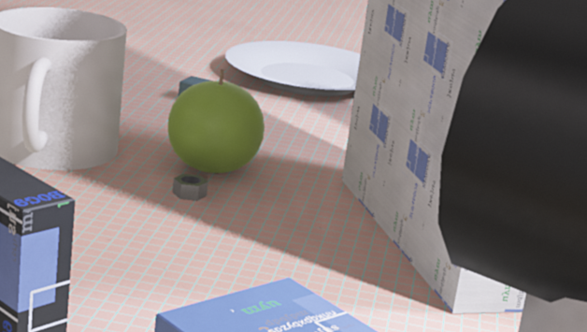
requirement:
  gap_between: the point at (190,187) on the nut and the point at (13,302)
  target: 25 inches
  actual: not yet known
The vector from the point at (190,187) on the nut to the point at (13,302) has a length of 9 inches.
